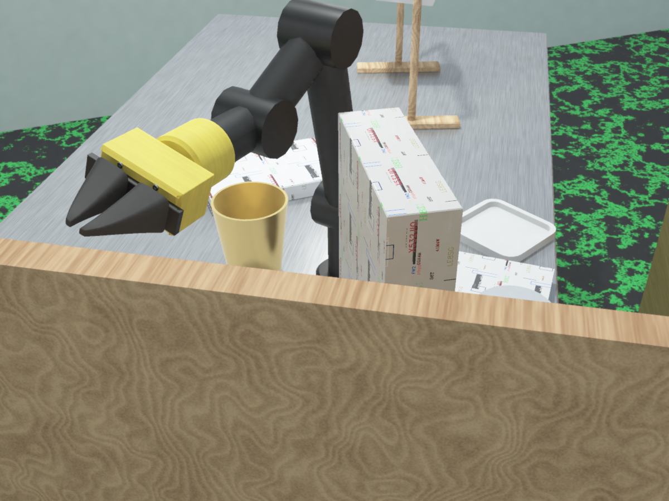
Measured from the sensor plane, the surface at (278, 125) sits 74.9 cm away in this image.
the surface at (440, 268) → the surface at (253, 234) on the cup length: 36.7 cm
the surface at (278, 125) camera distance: 74.9 cm
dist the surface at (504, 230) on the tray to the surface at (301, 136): 43.4 cm
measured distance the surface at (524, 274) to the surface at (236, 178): 46.6 cm
